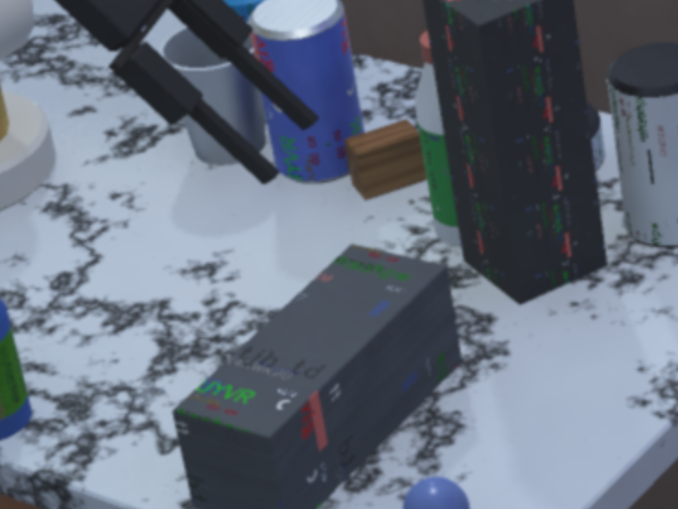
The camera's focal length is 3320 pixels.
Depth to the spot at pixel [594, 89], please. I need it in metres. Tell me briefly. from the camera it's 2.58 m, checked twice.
The answer is 2.58 m.
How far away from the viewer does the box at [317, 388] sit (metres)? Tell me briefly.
It's 1.87 m away.
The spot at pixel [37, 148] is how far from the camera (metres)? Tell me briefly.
2.23 m.
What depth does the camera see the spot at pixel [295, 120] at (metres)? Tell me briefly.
2.03 m.
